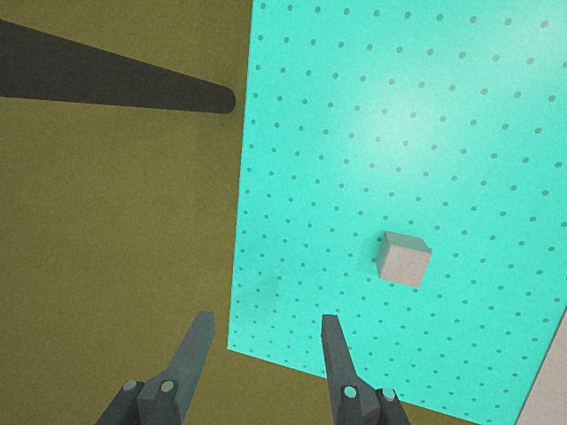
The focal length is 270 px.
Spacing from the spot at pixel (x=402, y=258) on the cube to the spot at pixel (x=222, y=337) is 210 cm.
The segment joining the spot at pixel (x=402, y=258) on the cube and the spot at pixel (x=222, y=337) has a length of 210 cm.
